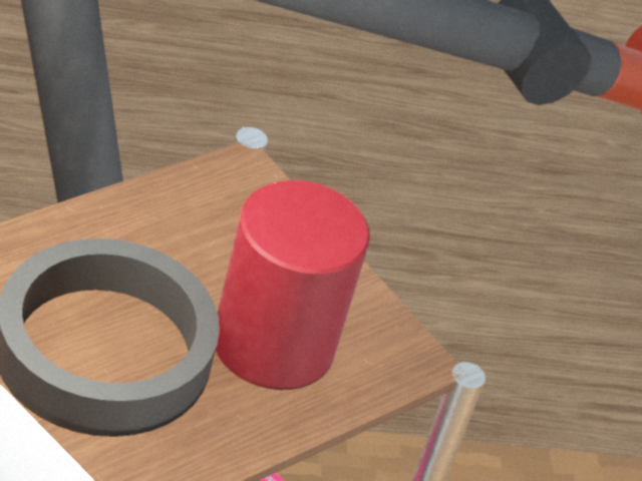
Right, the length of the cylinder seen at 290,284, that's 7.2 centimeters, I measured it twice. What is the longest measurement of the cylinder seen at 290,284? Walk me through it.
Real span = 7.2 cm (given)
Answer: 7.2 cm
